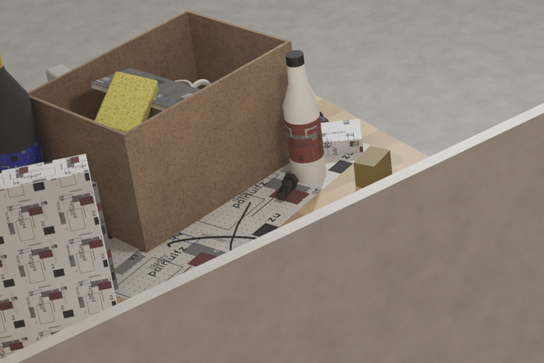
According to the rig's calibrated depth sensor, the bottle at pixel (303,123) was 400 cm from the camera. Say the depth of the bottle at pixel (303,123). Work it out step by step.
Distance from the camera ≈ 400.0 cm, as given
Answer: 400.0 cm
